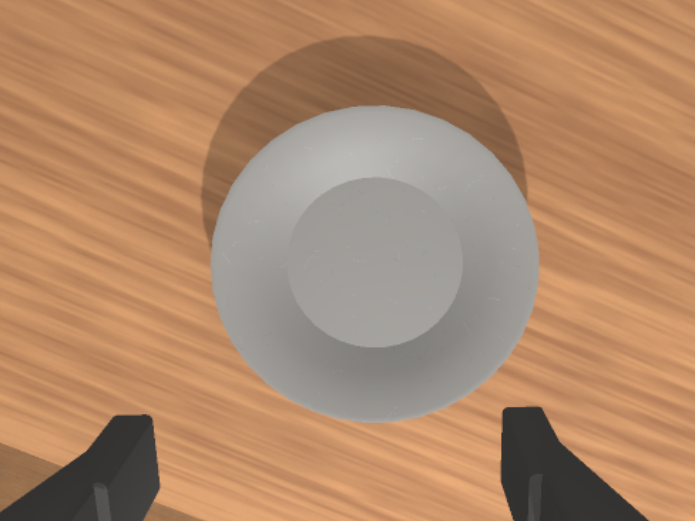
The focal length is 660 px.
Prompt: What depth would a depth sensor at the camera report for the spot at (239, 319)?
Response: 12.8 inches

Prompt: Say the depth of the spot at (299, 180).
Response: 12.3 inches

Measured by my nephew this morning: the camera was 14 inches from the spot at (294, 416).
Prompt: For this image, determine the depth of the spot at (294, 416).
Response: 14 inches

